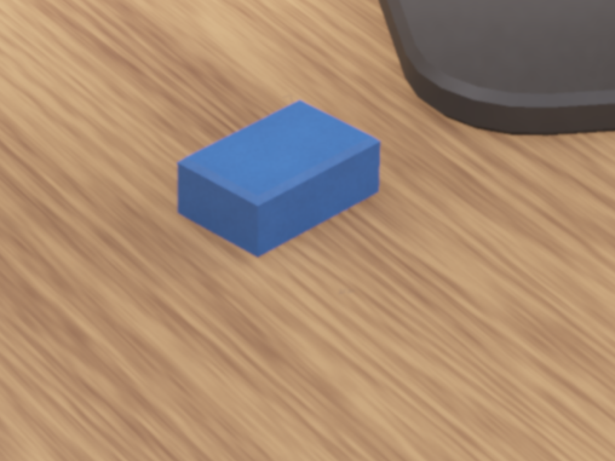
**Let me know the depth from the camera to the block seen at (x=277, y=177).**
Roughly 56.8 centimetres from the viewpoint.

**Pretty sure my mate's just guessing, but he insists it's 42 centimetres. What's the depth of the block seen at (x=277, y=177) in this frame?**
It's roughly 56.8 centimetres from the lens.

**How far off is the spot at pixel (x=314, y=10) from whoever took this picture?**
It's roughly 65.4 centimetres from the lens.

